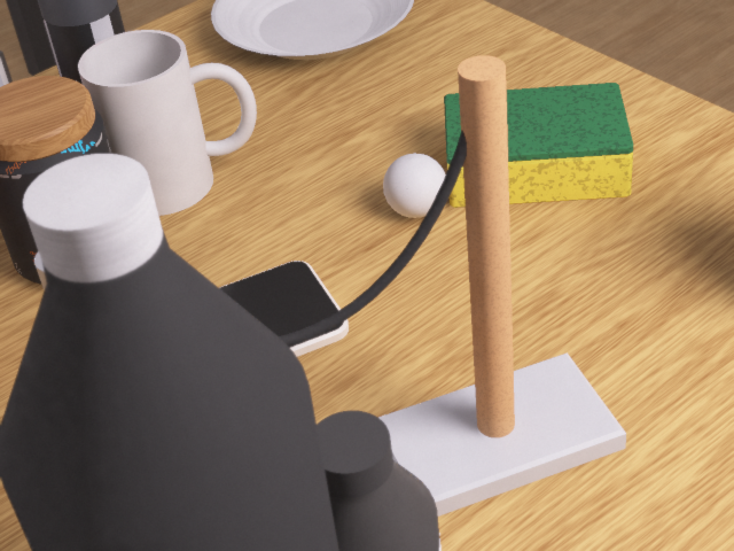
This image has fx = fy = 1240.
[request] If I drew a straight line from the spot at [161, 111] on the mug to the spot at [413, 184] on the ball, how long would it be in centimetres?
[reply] 16.1
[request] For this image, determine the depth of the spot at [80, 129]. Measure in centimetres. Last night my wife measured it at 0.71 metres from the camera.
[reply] 71
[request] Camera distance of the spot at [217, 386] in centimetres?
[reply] 31.6
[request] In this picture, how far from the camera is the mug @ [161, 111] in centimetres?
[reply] 76.5
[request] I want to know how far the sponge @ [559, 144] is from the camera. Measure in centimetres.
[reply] 76.2
